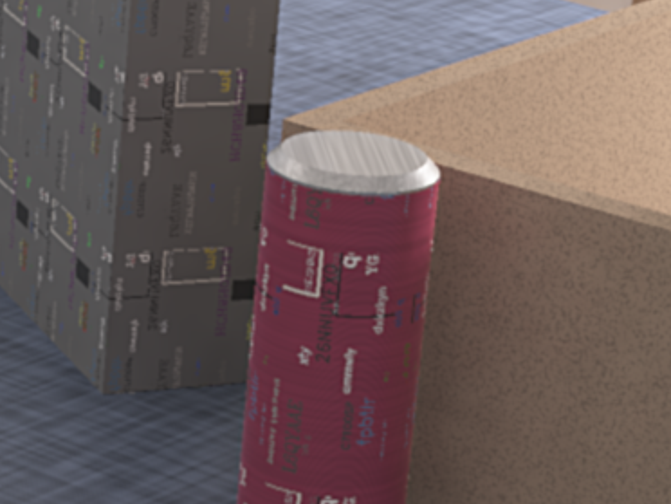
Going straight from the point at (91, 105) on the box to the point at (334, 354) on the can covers 196mm.
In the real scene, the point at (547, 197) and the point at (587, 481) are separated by 92mm, point to point.
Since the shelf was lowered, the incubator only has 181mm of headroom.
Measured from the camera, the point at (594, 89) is 1235mm away.
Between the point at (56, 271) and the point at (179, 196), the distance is 73mm.
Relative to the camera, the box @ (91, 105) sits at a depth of 1160mm.
